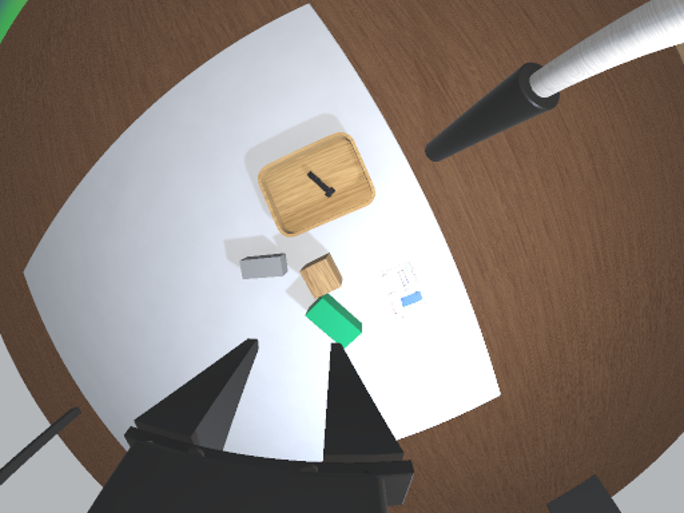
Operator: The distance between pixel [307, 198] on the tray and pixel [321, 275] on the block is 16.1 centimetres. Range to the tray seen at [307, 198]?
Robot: Depth: 57.8 centimetres.
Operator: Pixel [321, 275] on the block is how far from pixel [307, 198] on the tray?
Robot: 16.1 centimetres
